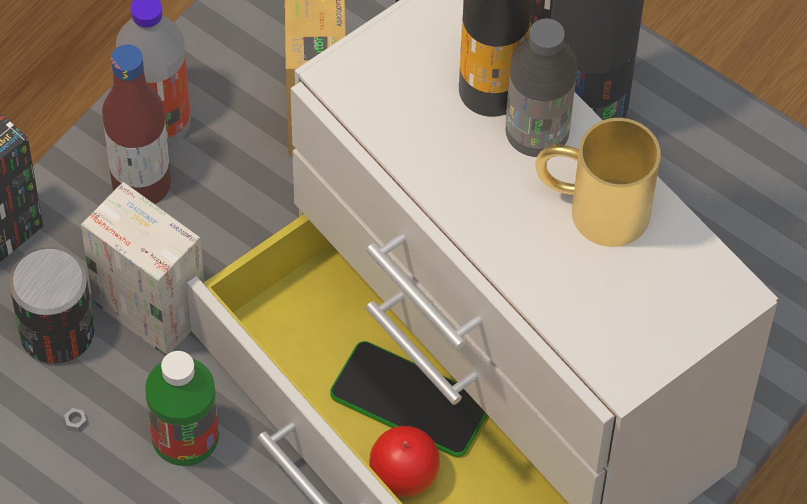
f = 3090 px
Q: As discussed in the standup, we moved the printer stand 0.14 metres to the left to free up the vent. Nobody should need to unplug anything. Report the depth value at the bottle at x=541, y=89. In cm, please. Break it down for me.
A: Actual span ≈ 5.7 cm
Edges: (509, 84), (574, 91)
Span in the image = √((574 − 509)² + (91 − 84)²) = 65 px
Distance = focal length × actual span / span in the image = 3090 × 5.7 / 65 = 271.0 cm
